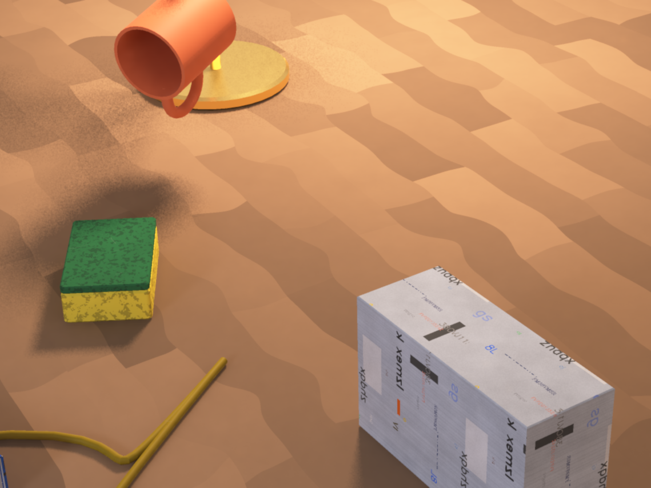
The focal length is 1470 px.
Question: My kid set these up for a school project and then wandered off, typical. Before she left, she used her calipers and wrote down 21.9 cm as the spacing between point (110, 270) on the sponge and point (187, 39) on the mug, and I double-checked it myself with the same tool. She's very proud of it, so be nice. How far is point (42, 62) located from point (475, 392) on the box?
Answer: about 81.7 cm

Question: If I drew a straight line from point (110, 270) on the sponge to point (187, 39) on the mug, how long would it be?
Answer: 21.9 cm

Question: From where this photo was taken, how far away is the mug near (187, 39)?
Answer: about 119.4 cm

